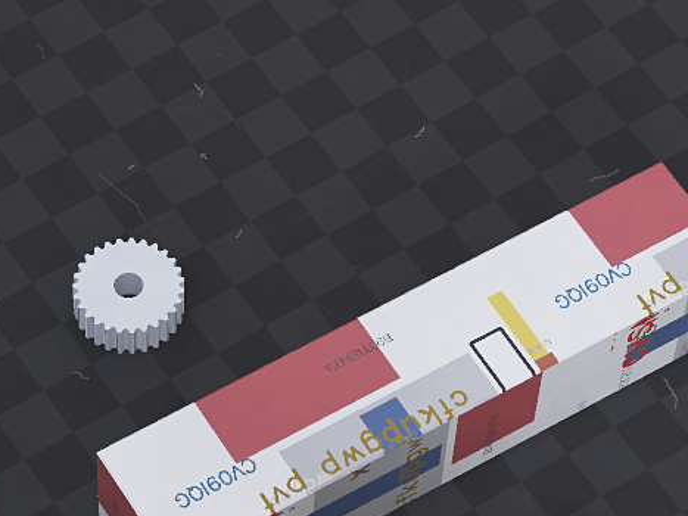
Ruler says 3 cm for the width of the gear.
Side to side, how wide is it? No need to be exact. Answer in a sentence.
For the gear, the width is 3 cm.
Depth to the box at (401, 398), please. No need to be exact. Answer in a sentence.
The depth of the box at (401, 398) is 89 cm.
